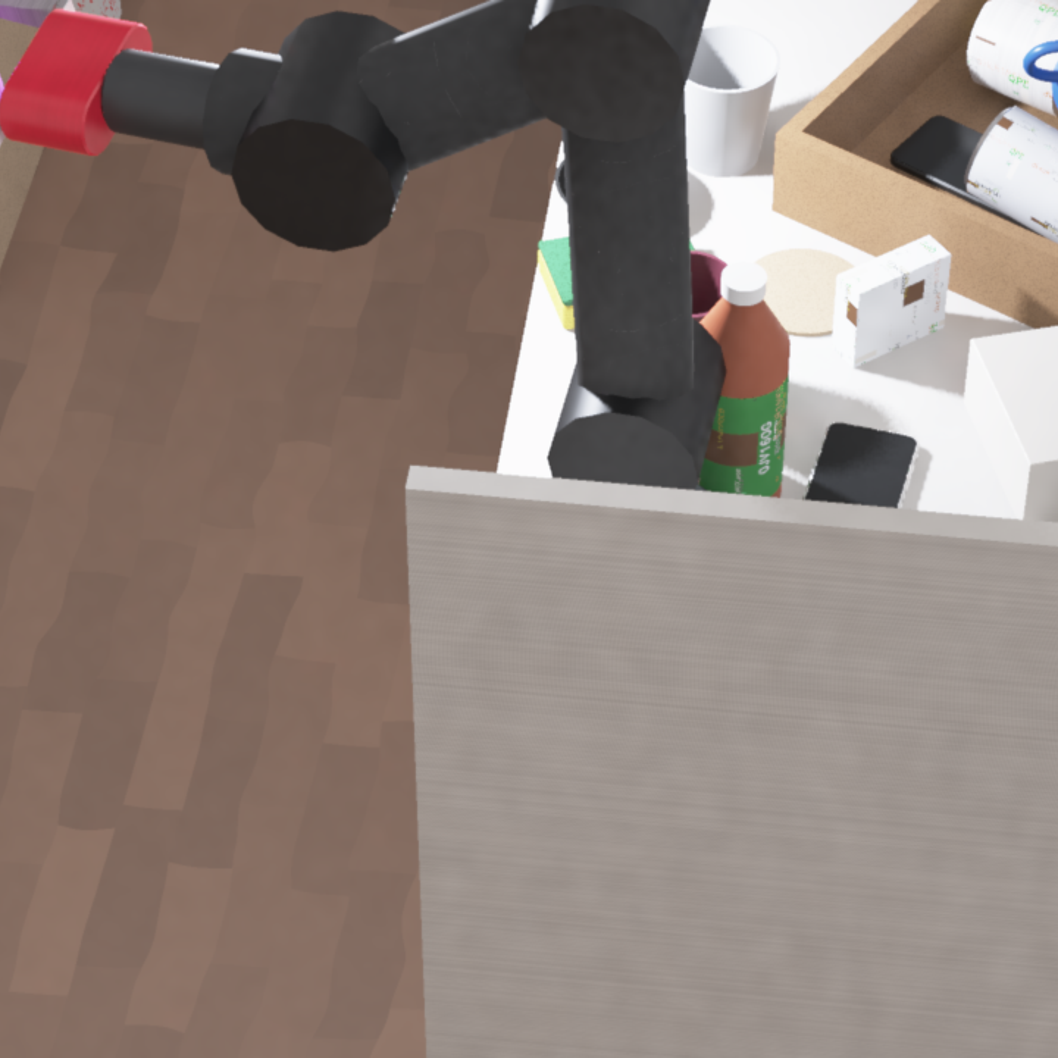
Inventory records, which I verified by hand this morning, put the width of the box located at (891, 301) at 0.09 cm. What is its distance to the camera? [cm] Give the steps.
0.09 cm can't be right, so I'll go by the picture.
Actual size: about 9.3 cm
Opposite edges: (834, 326), (948, 275)
Size in pixels = sqrt((948 - 834)^2 + (326 - 275)^2) = 125 px
Focal length: about 3580 px
Distance = focal length * actual size / size in pixels = 3580 * 9.3 / 125 = 266.4 cm
